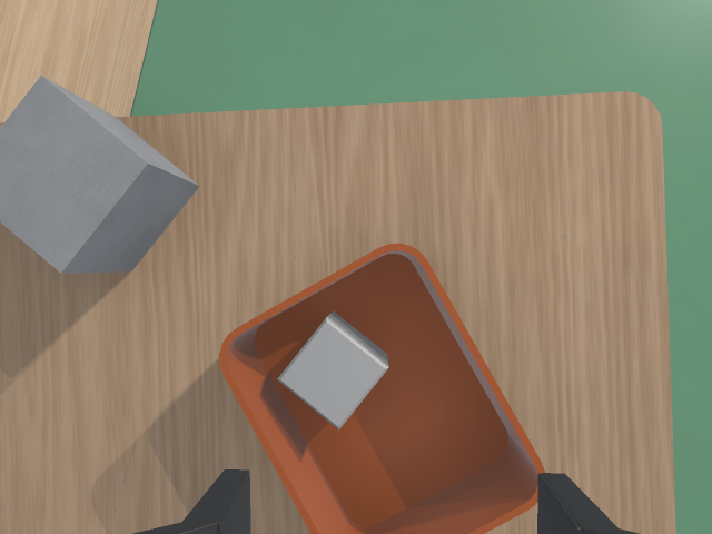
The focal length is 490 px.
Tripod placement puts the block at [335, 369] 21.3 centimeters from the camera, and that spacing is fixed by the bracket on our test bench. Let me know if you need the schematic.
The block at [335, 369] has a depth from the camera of 21.3 centimeters.
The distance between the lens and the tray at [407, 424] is 24.6 centimeters.
